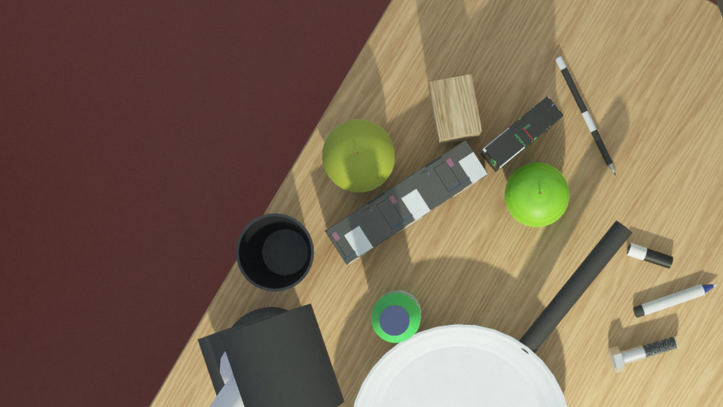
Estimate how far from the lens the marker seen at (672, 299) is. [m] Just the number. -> 1.24
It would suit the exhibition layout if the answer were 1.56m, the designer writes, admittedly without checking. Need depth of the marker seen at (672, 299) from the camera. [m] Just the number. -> 1.24
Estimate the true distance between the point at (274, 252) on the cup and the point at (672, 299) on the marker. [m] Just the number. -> 0.45
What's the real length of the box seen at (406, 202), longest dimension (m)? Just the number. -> 0.18
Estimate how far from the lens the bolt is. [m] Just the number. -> 1.24
